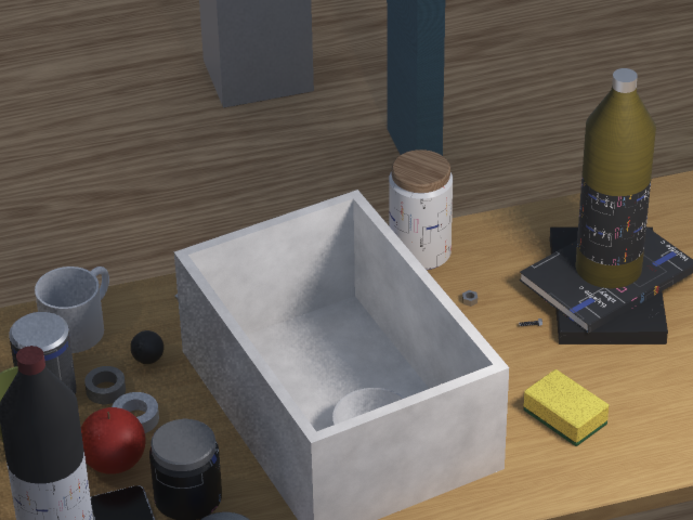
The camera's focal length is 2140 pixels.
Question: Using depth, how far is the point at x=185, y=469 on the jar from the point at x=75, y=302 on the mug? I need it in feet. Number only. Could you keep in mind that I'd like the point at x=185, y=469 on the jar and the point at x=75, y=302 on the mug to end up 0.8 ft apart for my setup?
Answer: 1.4

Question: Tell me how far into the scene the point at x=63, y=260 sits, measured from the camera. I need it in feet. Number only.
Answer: 13.6

